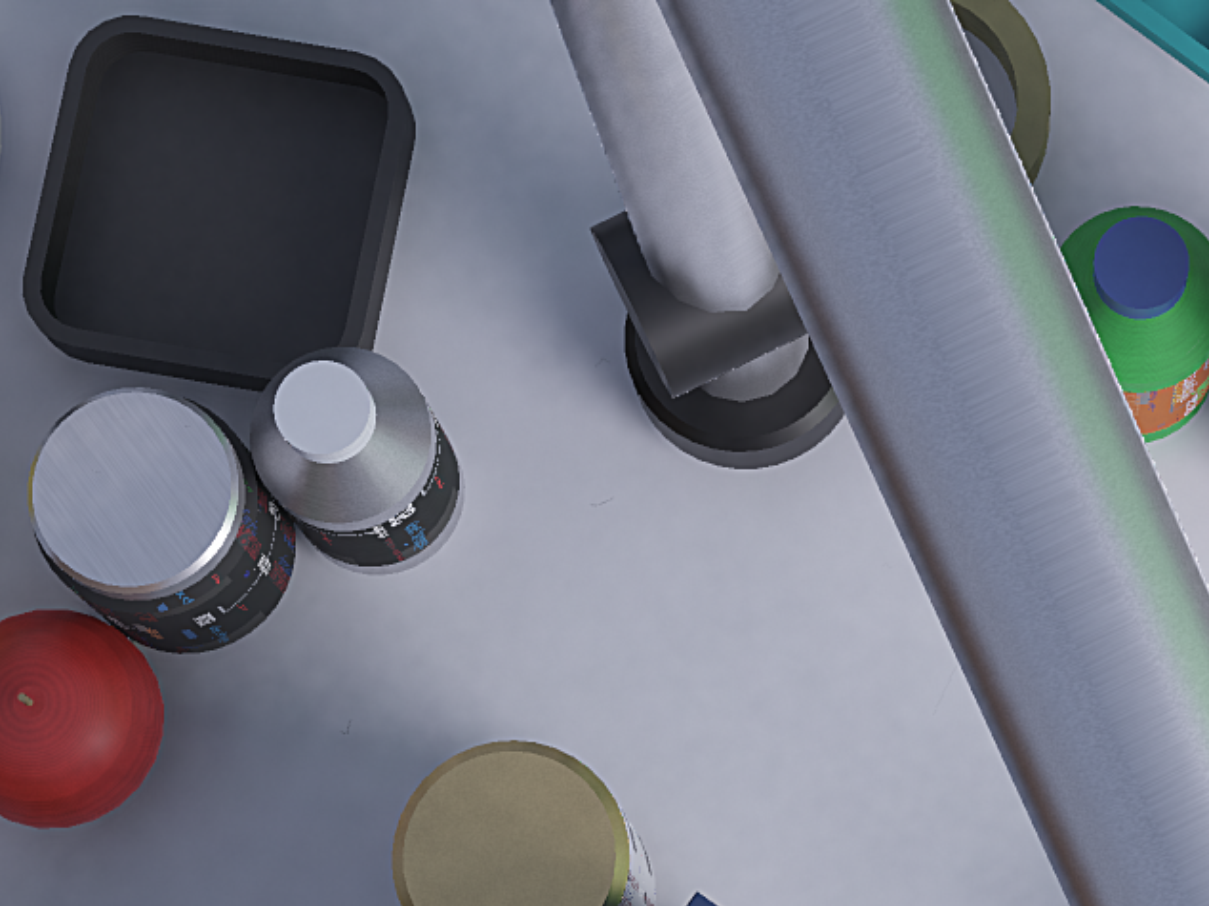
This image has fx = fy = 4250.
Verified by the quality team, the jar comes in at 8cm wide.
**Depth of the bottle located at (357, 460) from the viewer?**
153cm.

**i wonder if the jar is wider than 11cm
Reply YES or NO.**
NO.

